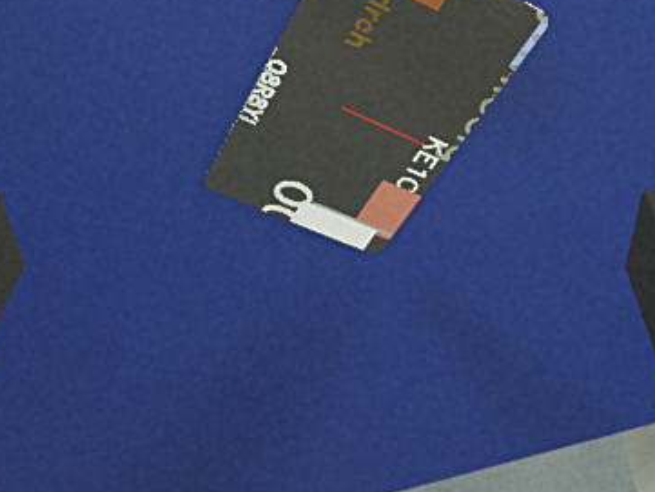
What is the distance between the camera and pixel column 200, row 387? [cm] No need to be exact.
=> 28 cm.
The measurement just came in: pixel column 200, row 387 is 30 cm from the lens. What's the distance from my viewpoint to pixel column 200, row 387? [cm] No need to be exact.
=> That's given as 30 cm.
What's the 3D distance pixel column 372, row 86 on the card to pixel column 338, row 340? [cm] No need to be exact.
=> It comes to 10 cm.
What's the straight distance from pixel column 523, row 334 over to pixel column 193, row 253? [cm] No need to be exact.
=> 11 cm
